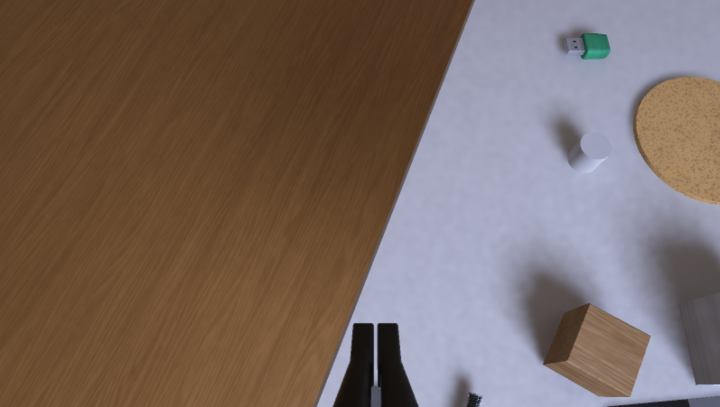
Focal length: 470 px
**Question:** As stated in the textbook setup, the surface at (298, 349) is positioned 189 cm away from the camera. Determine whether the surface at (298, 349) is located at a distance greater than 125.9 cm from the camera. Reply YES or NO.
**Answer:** YES

